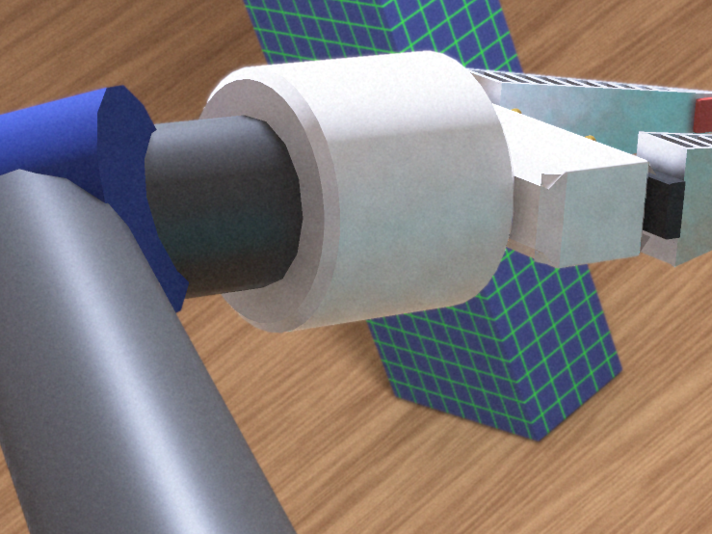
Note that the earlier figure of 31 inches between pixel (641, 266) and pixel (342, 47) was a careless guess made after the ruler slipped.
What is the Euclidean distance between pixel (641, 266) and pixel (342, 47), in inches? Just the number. 18
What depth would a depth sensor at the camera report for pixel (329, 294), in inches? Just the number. 29
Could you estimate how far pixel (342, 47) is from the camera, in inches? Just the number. 87
